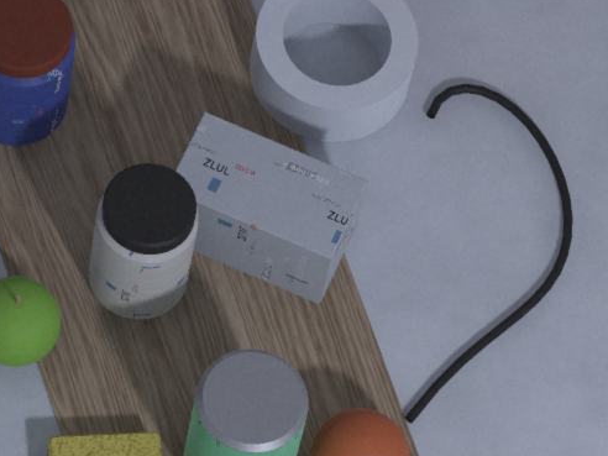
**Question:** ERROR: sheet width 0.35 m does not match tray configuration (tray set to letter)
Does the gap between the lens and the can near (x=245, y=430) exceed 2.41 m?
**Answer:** Yes.

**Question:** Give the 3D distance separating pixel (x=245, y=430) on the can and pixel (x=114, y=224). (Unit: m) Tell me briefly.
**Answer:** Around 0.17 m, point to point.

